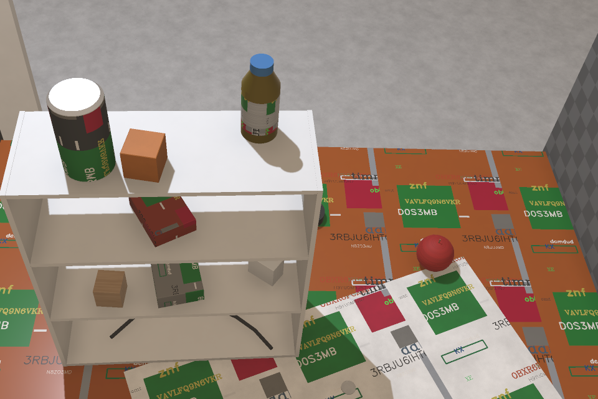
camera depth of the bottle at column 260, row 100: 36 in
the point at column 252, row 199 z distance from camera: 44 in
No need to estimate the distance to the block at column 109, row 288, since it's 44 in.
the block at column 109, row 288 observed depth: 44 in
